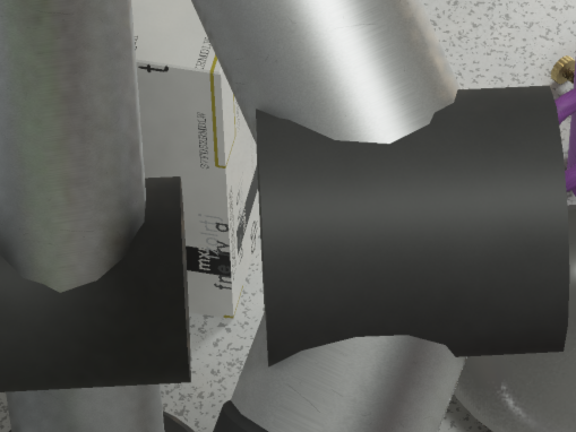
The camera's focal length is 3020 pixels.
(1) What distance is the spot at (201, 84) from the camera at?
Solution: Approximately 1301 millimeters.
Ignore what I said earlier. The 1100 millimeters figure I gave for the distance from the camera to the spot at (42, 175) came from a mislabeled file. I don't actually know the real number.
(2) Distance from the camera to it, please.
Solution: Approximately 1128 millimeters.
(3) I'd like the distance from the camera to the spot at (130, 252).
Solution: Approximately 1169 millimeters.
